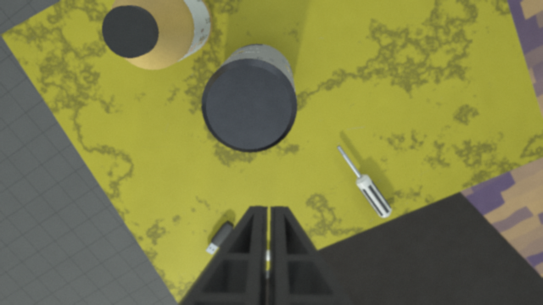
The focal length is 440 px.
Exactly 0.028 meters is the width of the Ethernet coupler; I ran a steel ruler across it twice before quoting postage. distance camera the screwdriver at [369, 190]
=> It's about 0.431 meters away.
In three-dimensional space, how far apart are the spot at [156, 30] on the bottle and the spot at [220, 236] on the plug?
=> Looks like 0.251 meters.
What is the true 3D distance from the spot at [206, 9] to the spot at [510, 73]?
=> Roughly 0.283 meters in a straight line.
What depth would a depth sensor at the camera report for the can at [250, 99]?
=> It's about 0.295 meters away.
